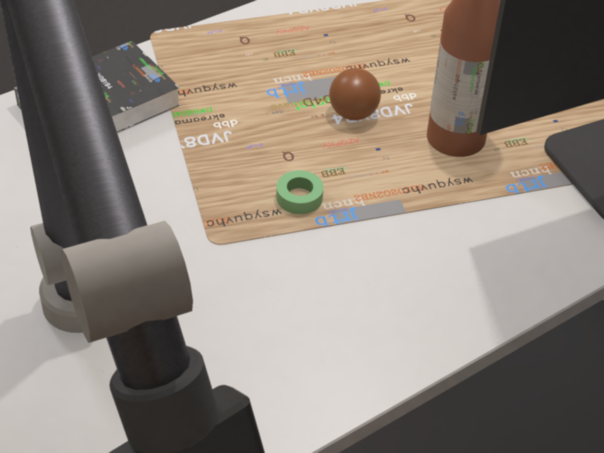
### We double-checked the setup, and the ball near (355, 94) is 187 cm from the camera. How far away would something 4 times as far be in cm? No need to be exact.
That would be 748 cm.

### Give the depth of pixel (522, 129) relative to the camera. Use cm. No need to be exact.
Depth: 193 cm.

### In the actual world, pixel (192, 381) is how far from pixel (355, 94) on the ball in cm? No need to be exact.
I get 95 cm.

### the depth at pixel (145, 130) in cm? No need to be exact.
Depth: 190 cm.

